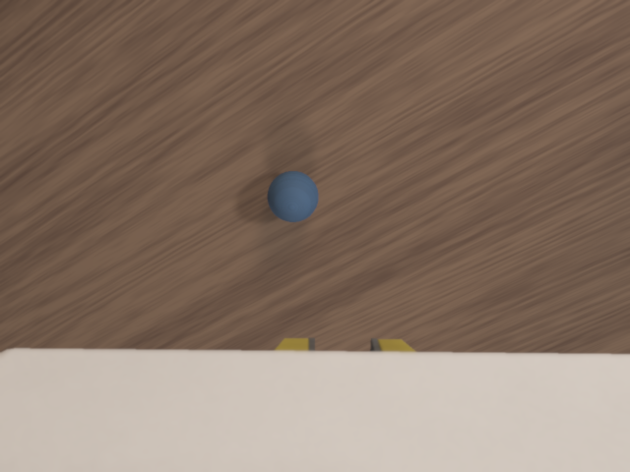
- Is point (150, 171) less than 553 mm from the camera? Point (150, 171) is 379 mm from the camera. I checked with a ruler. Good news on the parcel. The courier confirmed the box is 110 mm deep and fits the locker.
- Yes.
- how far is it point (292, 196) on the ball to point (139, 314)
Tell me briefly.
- It comes to 206 mm.
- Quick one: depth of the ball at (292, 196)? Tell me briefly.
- The camera is 349 mm from the ball at (292, 196).
